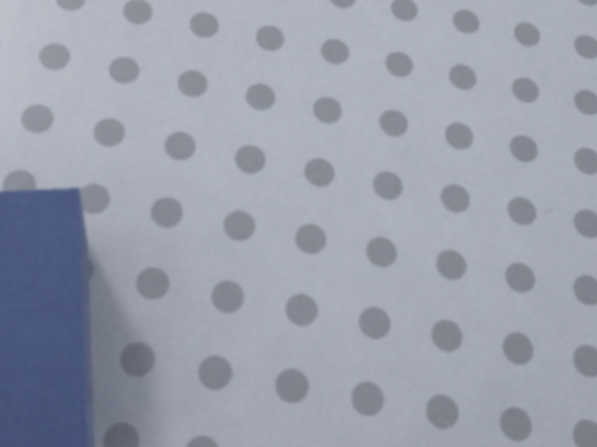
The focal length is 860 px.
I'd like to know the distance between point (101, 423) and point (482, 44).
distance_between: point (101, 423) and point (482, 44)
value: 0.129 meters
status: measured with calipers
0.129 meters
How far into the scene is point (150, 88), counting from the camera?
0.198 meters
